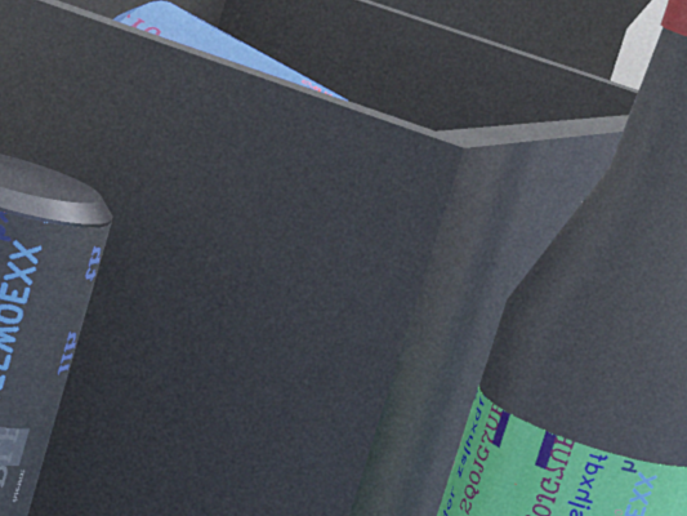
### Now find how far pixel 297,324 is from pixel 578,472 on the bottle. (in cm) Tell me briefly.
It's about 8.9 cm.

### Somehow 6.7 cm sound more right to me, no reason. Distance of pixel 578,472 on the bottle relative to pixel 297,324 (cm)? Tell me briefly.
I get 8.9 cm.

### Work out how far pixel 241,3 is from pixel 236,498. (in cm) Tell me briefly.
My estimate is 33.8 cm.

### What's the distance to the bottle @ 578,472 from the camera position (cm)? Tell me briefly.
Roughly 69 cm from the viewpoint.

